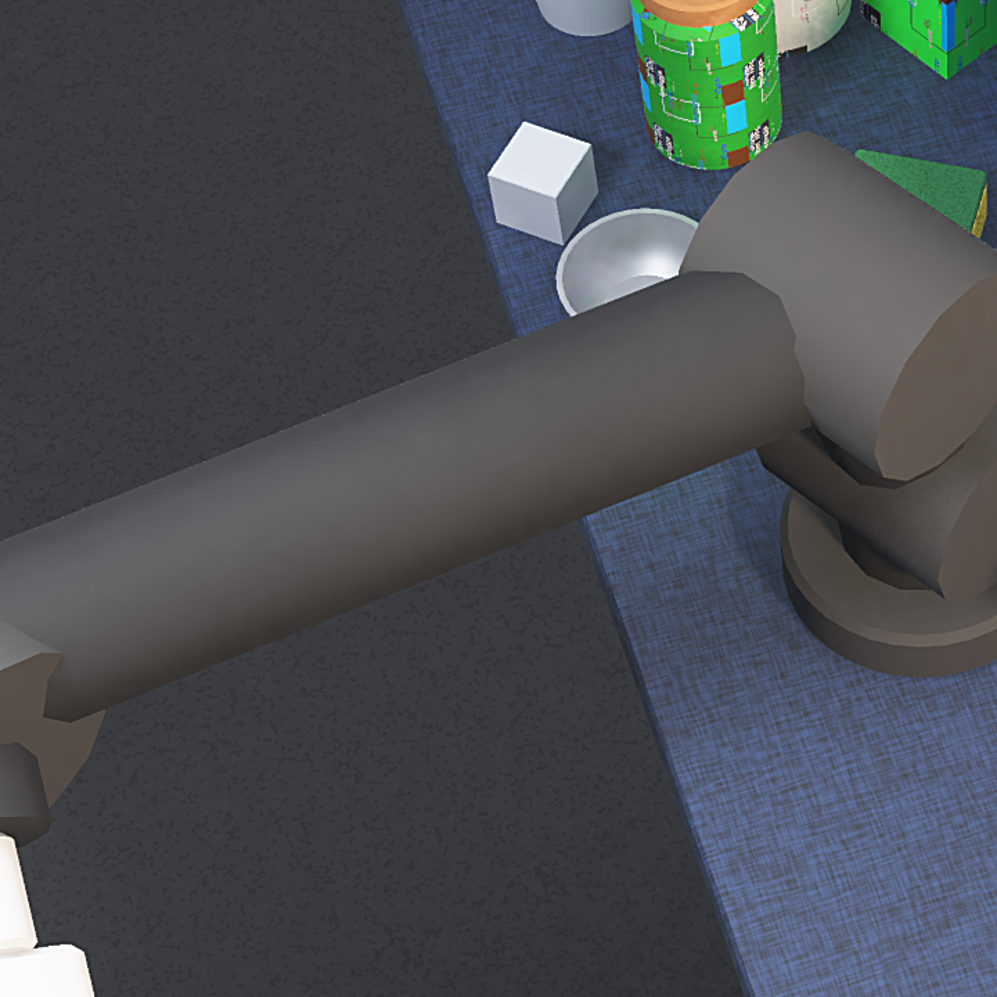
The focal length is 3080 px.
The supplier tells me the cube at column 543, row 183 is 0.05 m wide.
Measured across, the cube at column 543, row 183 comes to 0.05 m.
